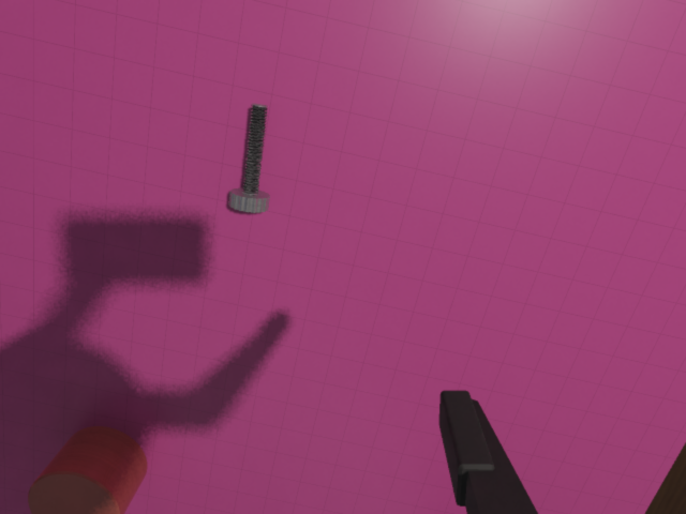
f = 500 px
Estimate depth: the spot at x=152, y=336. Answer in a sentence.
The camera is separated from the spot at x=152, y=336 by 0.283 metres.

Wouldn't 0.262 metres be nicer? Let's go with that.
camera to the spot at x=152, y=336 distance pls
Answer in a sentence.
The depth of the spot at x=152, y=336 is 0.283 metres.

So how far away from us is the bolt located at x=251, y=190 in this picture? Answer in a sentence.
The camera is separated from the bolt located at x=251, y=190 by 0.237 metres.

